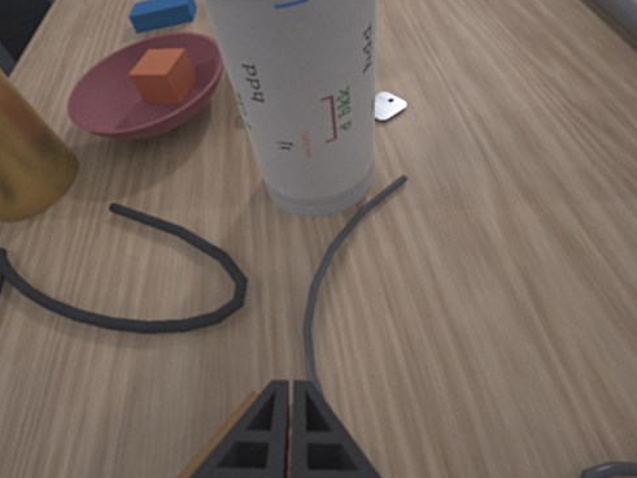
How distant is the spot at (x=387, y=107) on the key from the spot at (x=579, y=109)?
103 mm
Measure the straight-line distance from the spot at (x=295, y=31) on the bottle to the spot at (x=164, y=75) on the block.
170 mm
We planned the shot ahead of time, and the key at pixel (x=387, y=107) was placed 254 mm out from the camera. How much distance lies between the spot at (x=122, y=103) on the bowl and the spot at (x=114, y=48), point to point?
115 mm
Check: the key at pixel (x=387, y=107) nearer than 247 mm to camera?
nope
